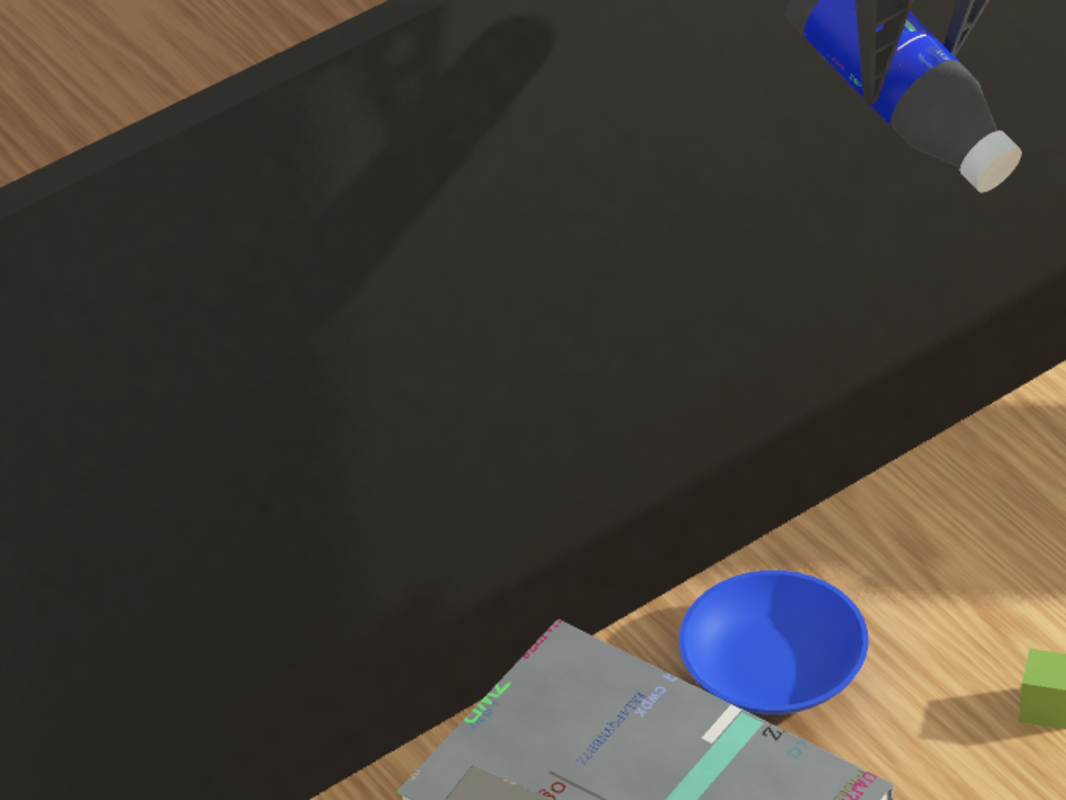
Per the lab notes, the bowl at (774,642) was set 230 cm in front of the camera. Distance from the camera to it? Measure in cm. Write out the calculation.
Depth = 230.0 cm, as given
No estimate is needed, so the answer is 230.0 cm.
